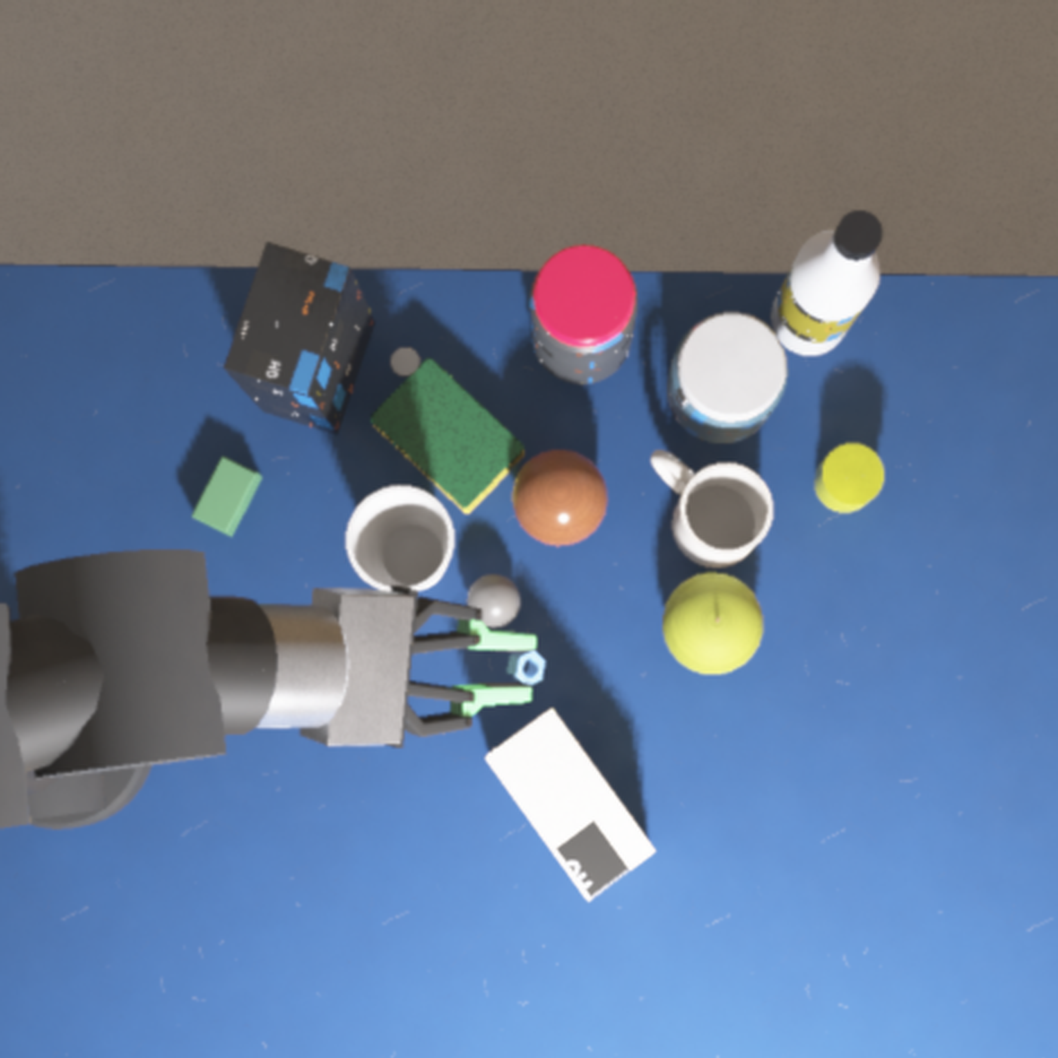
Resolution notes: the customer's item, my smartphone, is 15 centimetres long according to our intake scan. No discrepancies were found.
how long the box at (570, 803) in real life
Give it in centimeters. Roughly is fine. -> 12 centimetres.
